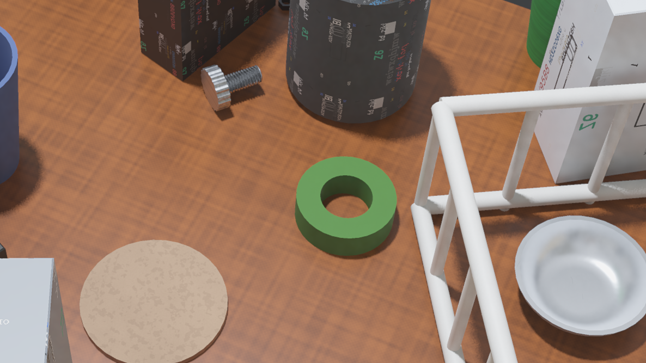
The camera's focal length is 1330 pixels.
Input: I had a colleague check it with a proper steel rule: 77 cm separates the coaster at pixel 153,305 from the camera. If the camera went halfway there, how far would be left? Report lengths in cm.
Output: It works out to 38.5 cm.
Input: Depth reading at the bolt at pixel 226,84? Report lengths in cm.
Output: 84.5 cm from the camera.
